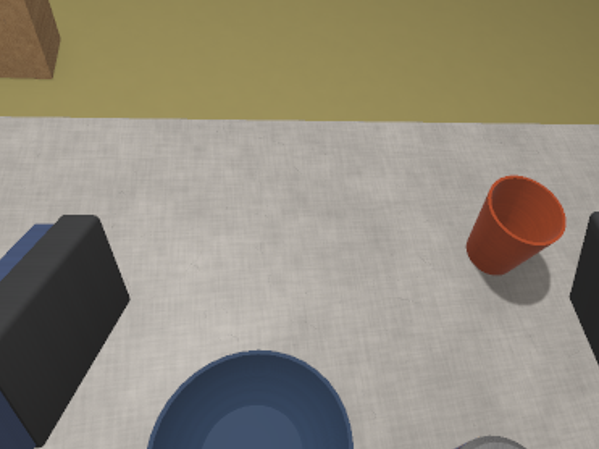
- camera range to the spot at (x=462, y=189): 52 cm
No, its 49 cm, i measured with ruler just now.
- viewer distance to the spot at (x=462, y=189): 49 cm
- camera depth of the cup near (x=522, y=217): 43 cm
